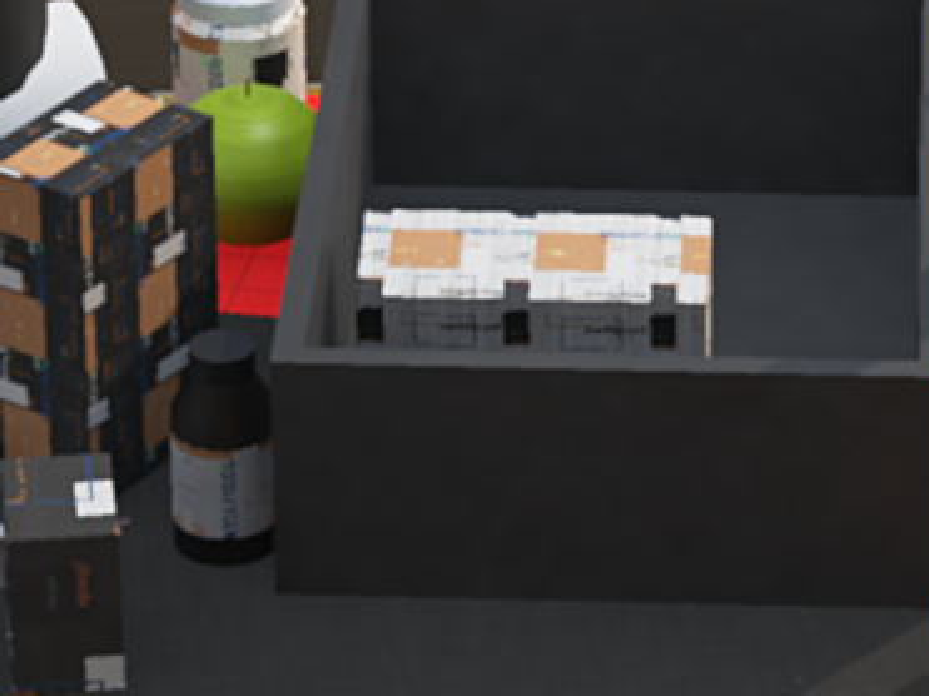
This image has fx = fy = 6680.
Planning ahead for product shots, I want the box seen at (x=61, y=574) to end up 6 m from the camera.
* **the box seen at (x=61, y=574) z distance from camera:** 2.89 m.
